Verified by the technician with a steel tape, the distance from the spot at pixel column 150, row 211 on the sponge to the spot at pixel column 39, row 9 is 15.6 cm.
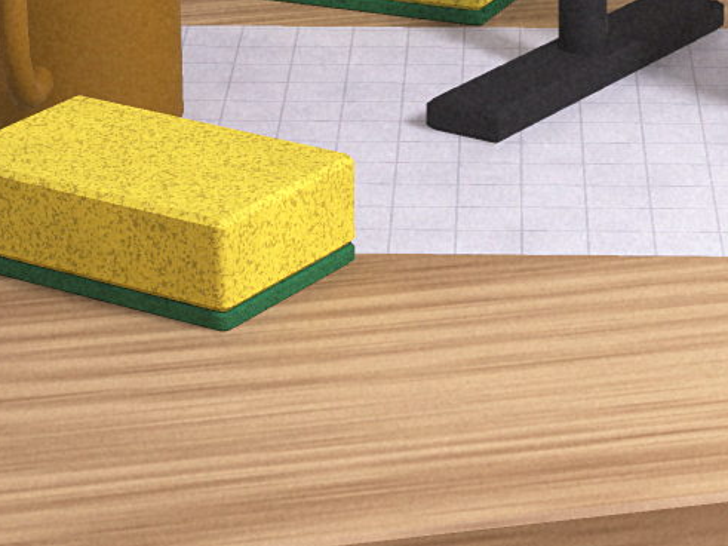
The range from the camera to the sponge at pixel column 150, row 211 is 99.5 cm.
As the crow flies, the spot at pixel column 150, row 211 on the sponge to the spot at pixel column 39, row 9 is 15.6 cm.
